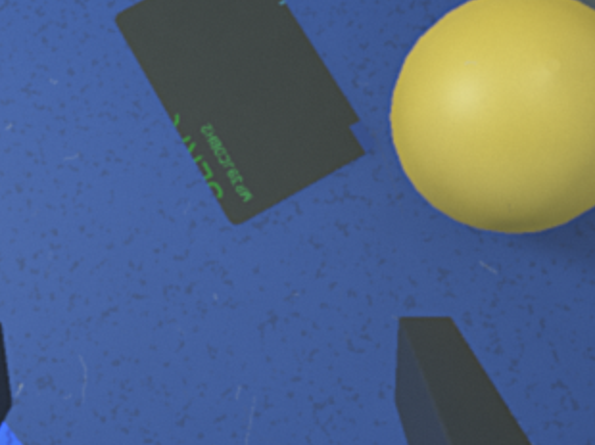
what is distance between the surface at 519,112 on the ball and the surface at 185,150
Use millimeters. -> 110 millimetres
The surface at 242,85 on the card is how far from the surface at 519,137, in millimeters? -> 101 millimetres
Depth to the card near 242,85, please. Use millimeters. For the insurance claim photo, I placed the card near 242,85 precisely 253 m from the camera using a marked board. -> That 253 m doesn't fit this picture. I'd estimate 253 millimetres.
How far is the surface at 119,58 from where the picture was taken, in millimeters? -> 256 millimetres
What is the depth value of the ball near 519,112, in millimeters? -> 185 millimetres
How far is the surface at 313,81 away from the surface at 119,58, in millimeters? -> 66 millimetres
